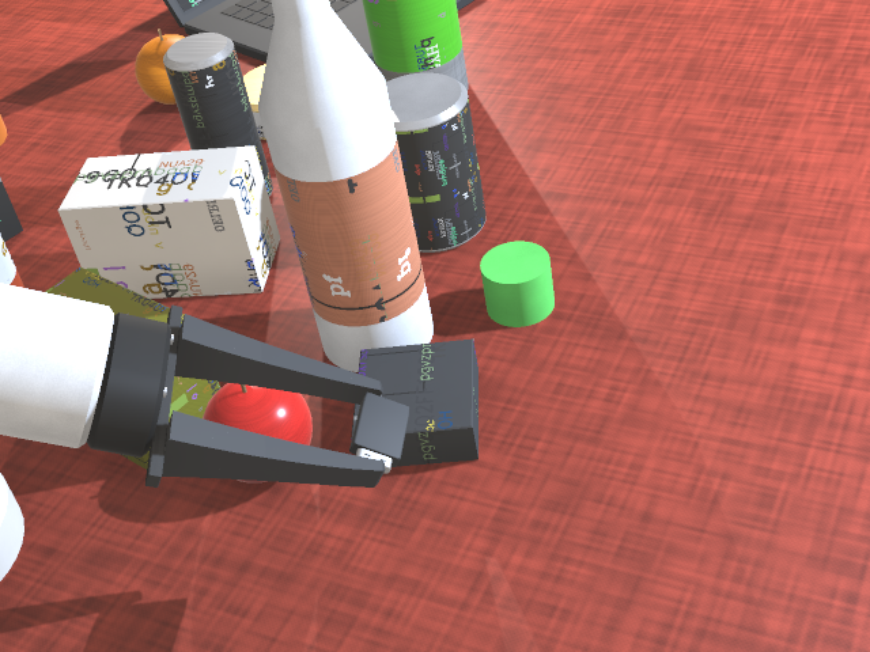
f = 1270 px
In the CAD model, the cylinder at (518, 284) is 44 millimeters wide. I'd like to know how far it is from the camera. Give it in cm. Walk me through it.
Actual span ≈ 4.4 cm (from the question)
Endpoints: (484, 288), (551, 280)
Span in the image = √((551 - 484)² + (288 - 280)²) = 67 px
Depth = focal length × actual span / span in the image = 1270 × 4.4 / 67 = 83.4 cm
